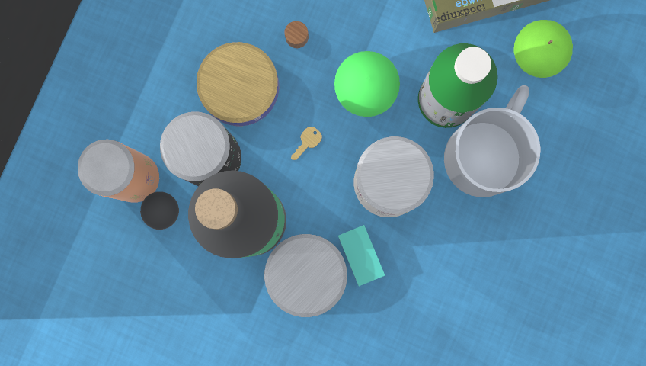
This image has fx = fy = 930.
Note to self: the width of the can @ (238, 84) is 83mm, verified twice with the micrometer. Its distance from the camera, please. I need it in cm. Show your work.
True size = 8.3 cm (from the question)
Endpoints: (196, 83), (278, 83)
Size in the image = 278 - 196 = 82 px
Distance from the camera = focal length * true size / size in the image = 930 * 8.3 / 82 = 94.1 cm
